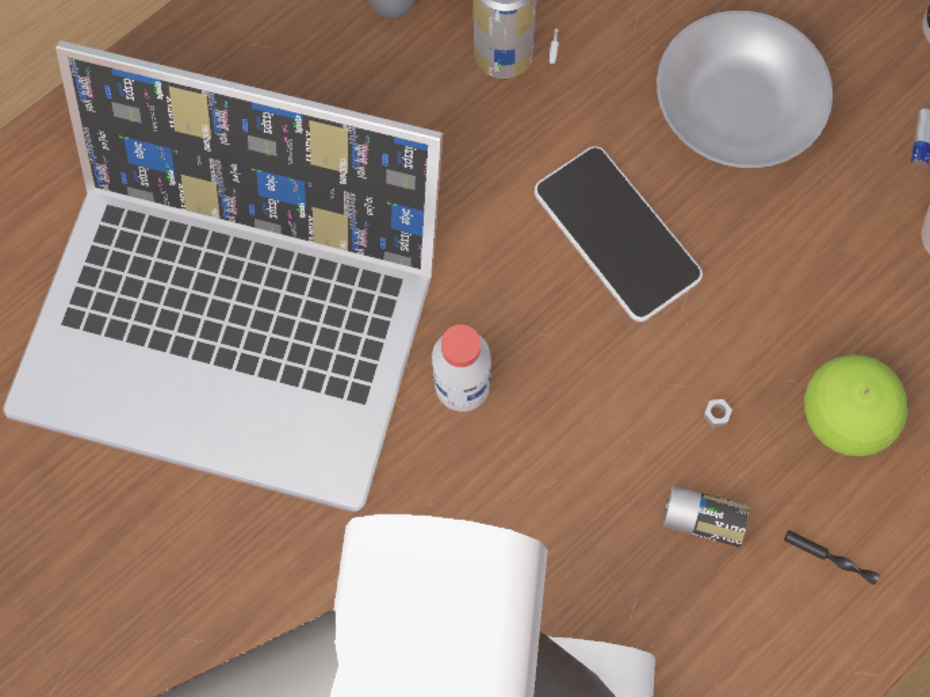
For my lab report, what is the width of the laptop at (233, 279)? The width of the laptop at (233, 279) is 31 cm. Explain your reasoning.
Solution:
Real span = 31.0 cm (your figure)
No estimate is needed, so the answer is 31.0 cm.
